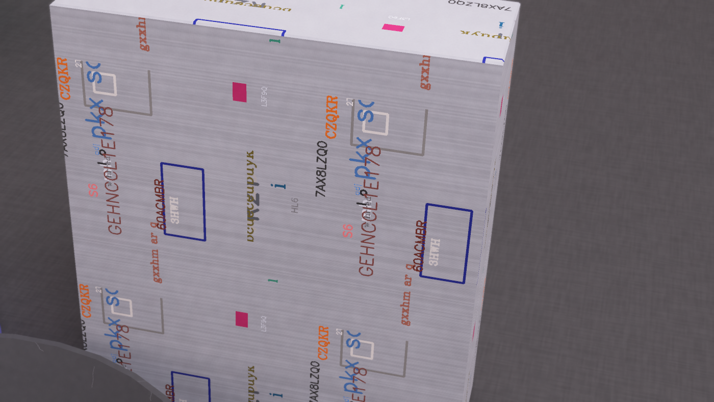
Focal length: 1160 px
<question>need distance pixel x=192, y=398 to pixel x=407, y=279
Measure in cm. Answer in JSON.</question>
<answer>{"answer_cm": 12.7}</answer>
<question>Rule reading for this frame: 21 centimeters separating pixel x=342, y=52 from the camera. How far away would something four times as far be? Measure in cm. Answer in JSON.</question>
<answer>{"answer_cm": 84}</answer>
